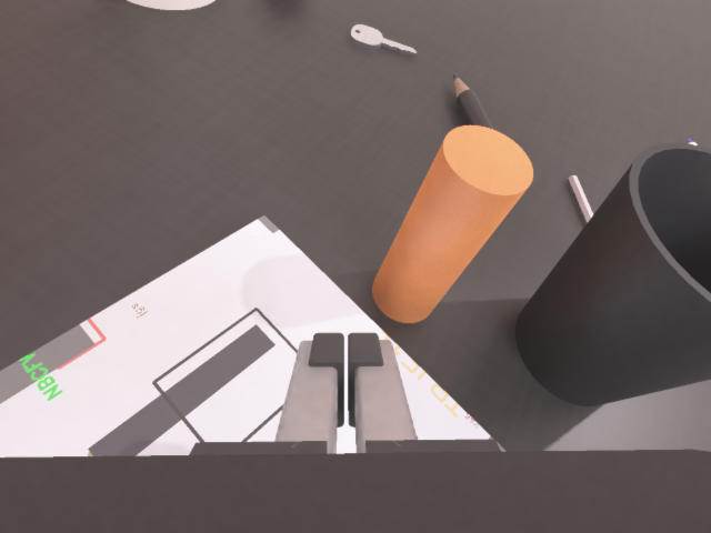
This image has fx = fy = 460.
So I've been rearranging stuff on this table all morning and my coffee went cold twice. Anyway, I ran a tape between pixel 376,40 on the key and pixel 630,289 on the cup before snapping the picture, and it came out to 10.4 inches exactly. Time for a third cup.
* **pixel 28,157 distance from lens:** 8.7 inches.
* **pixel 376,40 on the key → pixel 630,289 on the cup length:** 10.4 inches.
